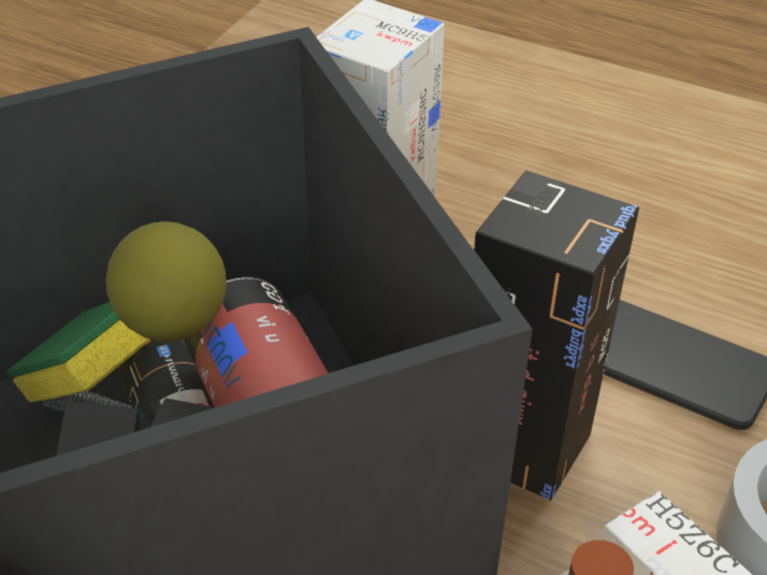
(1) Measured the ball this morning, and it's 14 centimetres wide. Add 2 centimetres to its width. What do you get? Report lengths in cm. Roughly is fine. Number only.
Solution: 16
